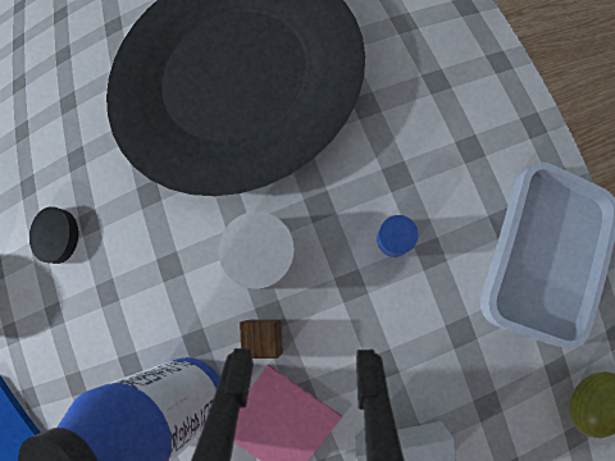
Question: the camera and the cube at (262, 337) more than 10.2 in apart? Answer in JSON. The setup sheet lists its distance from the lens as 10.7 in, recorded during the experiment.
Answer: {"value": true}

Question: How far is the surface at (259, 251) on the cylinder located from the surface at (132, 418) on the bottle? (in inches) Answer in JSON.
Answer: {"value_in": 5.2}

